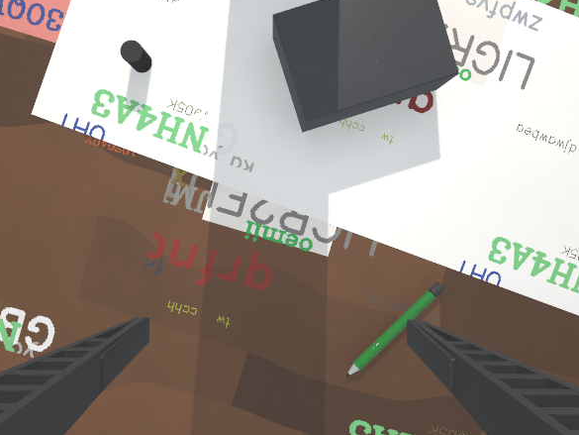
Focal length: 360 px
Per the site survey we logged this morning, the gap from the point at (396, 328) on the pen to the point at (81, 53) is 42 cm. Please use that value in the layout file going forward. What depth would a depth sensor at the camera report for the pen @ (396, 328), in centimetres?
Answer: That's 36.9 cm.
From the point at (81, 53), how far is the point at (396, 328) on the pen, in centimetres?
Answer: 42 cm, going by the figure you gave.
